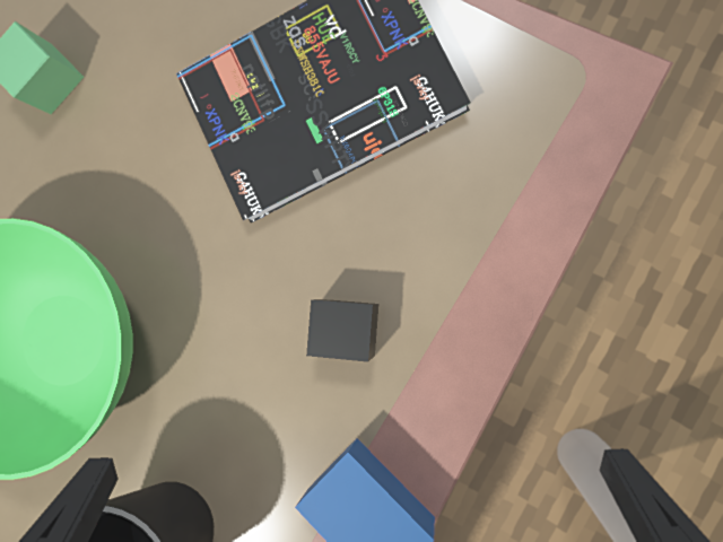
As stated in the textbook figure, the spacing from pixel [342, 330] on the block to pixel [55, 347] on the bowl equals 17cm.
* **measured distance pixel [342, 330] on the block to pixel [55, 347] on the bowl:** 17cm
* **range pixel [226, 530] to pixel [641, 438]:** 71cm
